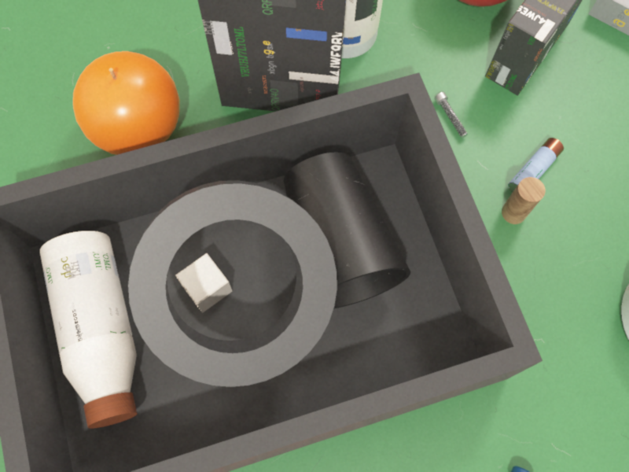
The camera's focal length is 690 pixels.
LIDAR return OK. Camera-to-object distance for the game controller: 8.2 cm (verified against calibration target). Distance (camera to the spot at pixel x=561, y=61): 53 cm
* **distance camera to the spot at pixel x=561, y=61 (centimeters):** 53
